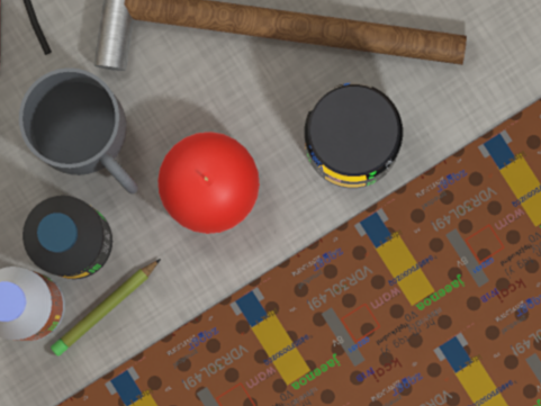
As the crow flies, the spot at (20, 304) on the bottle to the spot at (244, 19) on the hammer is 0.32 metres.
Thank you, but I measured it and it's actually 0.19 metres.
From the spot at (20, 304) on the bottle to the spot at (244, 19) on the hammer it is 0.19 metres.
